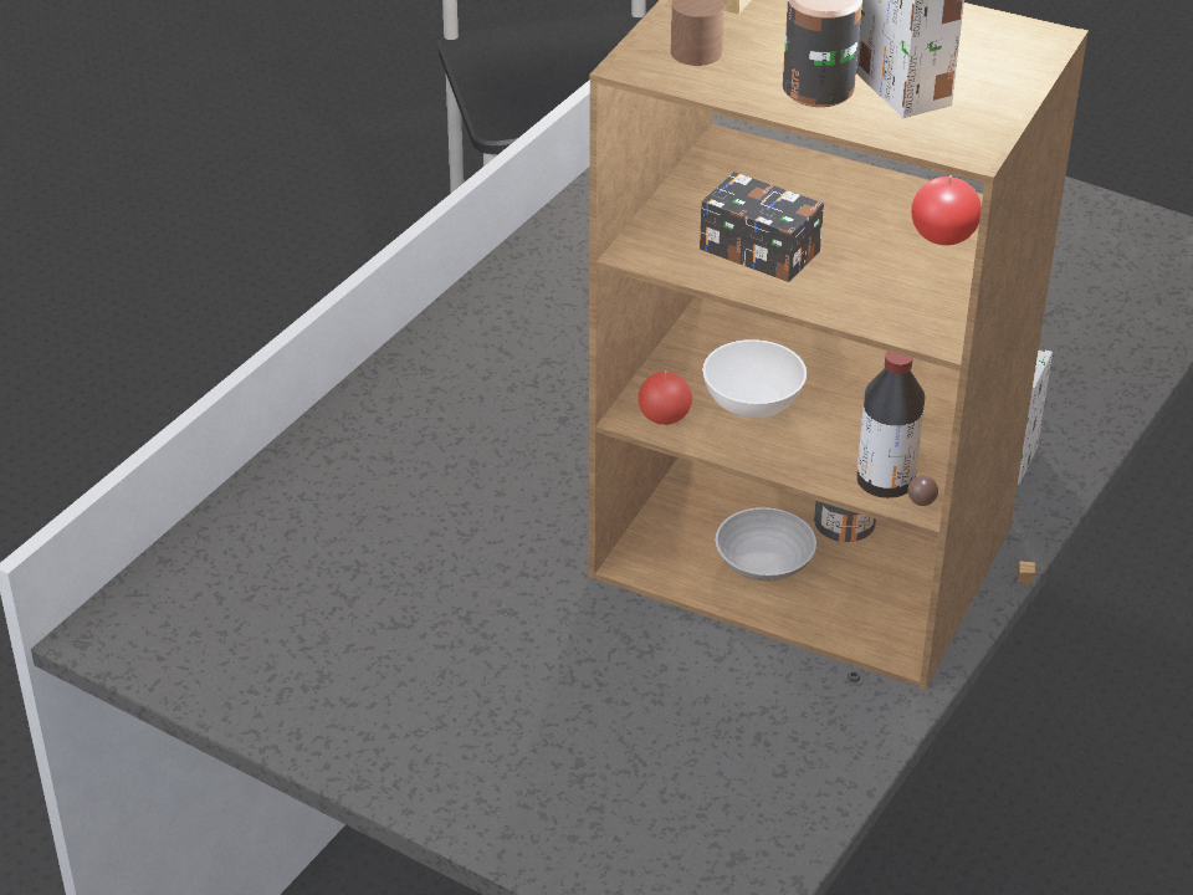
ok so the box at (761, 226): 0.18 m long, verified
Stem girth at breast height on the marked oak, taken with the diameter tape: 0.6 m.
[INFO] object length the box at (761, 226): 0.18 m
